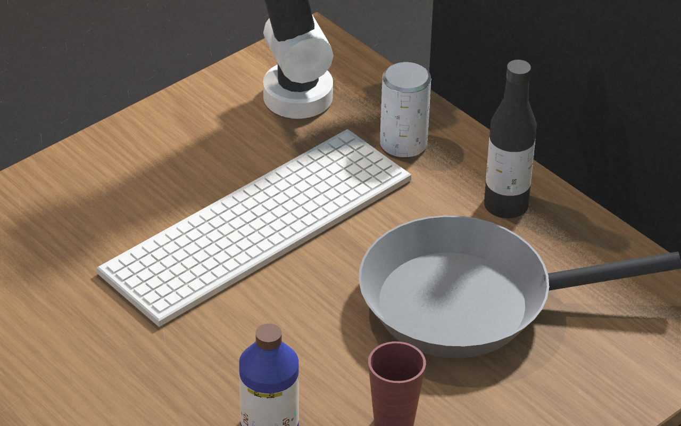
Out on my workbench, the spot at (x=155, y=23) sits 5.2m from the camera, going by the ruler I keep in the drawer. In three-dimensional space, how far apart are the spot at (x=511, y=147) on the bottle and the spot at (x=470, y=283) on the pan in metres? 0.24m
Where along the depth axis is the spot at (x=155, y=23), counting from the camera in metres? 5.2m
